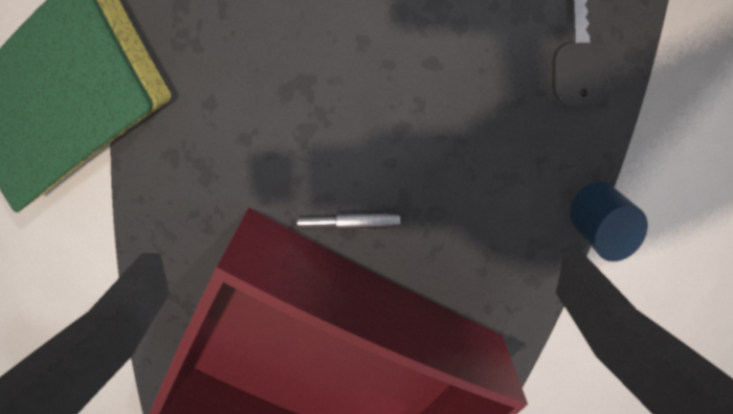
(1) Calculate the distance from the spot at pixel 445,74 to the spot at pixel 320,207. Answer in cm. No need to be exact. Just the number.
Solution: 8
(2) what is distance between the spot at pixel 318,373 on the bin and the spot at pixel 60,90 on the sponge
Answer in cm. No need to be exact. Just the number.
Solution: 19
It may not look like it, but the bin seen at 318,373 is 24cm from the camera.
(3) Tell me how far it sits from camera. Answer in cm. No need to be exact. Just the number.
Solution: 24
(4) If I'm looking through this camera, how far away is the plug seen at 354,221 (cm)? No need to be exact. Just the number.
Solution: 20
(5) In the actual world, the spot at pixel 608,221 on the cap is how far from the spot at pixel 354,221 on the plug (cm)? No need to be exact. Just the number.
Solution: 11
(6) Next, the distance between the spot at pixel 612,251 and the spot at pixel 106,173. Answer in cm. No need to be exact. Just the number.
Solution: 24
